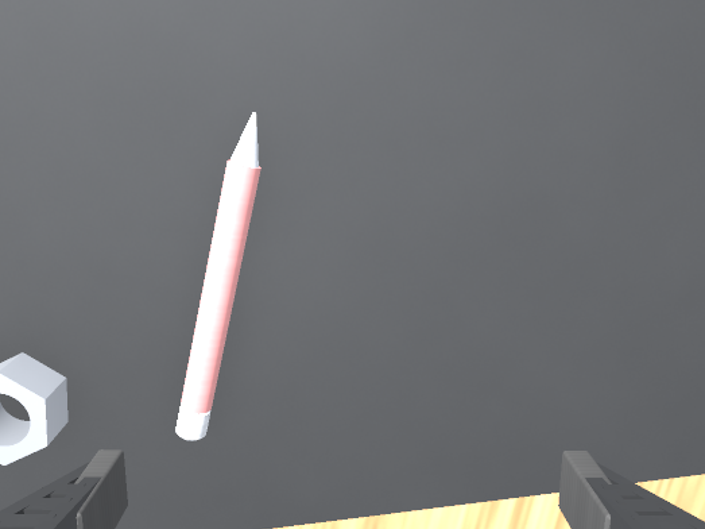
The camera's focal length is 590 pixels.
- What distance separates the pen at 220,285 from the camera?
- Maybe 16.1cm.
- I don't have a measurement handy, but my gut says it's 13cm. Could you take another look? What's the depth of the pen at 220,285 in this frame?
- It's roughly 16.1cm from the lens.
